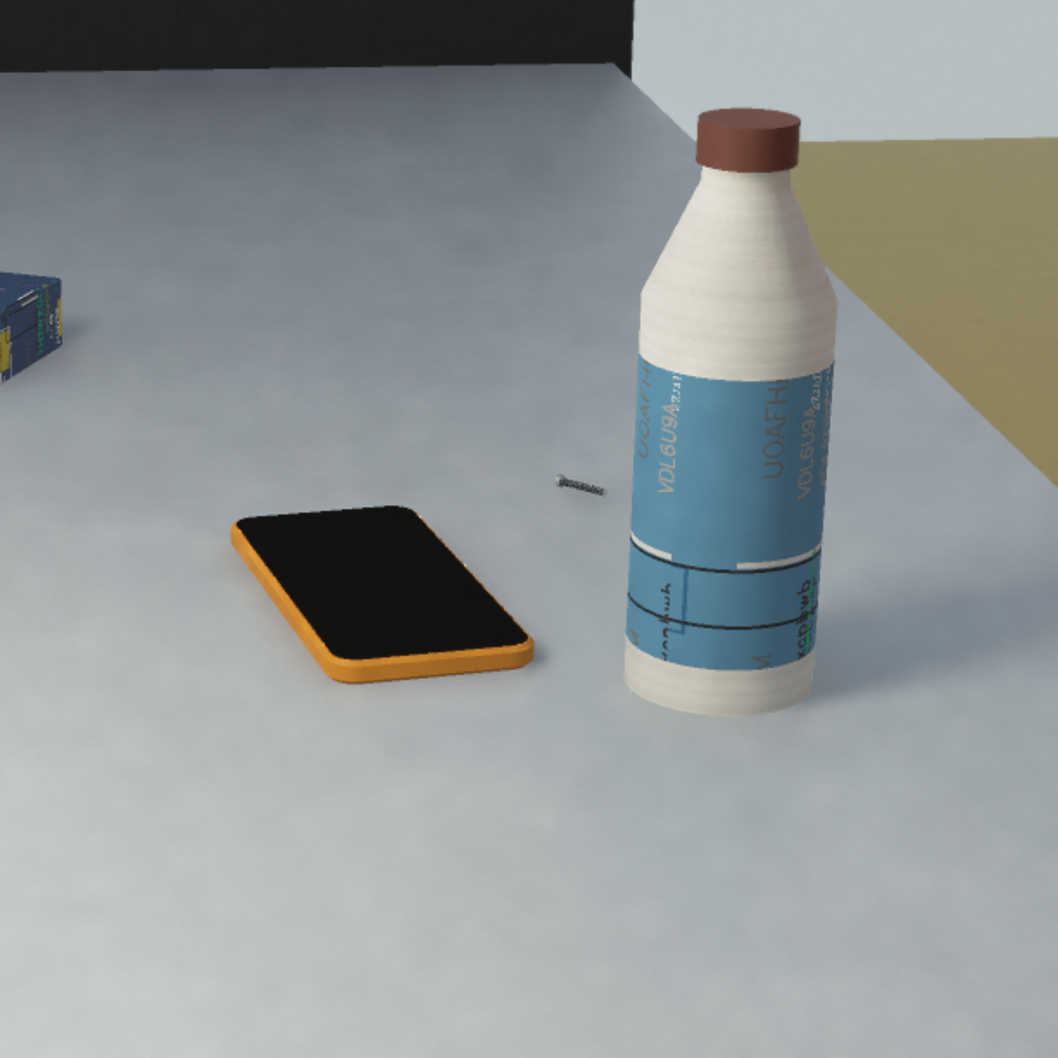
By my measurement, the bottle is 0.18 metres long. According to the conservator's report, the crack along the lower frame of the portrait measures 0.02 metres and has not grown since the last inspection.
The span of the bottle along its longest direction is 0.18 metres.
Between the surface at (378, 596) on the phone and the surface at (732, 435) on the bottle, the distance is 0.149 metres.
